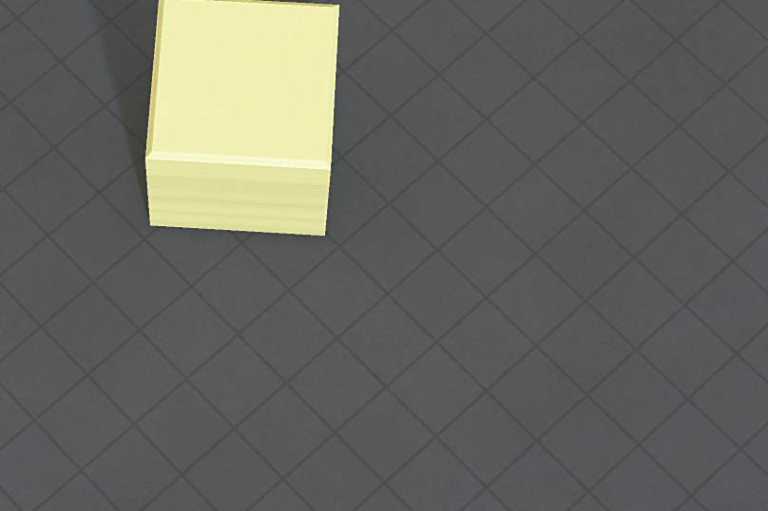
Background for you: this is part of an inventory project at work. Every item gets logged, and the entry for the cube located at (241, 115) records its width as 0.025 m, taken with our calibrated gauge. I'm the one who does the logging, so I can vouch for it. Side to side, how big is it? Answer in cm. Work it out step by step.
True size = 2.5 cm, as given
So the width is 2.5 cm.
